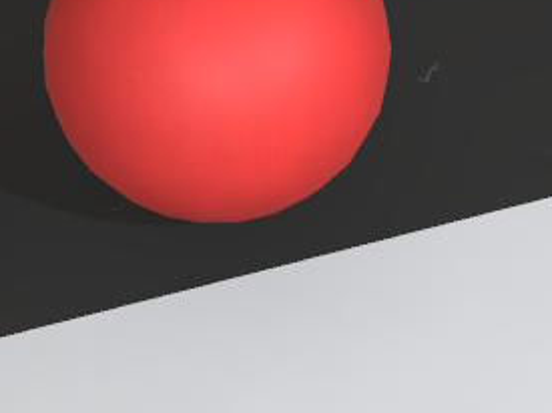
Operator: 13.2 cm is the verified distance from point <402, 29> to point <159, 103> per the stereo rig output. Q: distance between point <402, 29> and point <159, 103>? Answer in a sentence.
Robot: As the crow flies, point <402, 29> to point <159, 103> is 13.2 cm.
